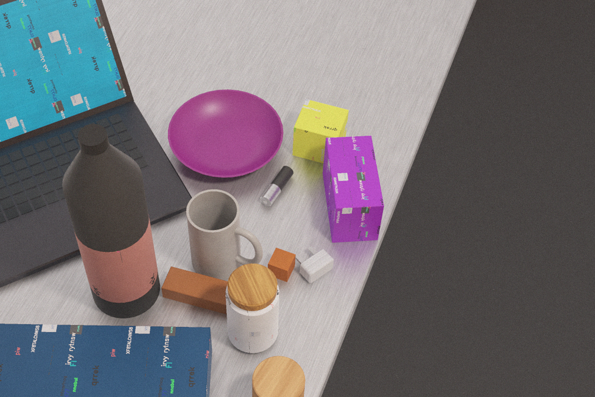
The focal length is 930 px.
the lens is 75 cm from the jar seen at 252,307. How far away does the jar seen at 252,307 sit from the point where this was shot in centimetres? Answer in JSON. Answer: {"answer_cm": 75}
